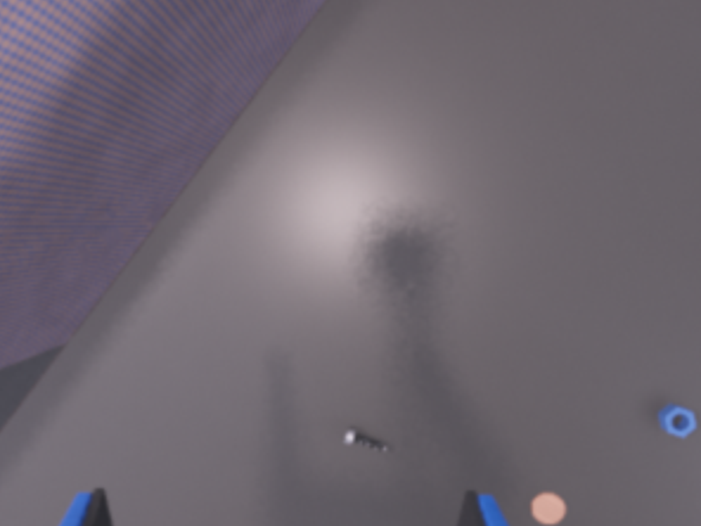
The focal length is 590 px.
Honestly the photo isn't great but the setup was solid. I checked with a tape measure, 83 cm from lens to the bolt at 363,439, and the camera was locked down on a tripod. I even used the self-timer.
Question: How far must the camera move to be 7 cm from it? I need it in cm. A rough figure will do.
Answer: 76 cm

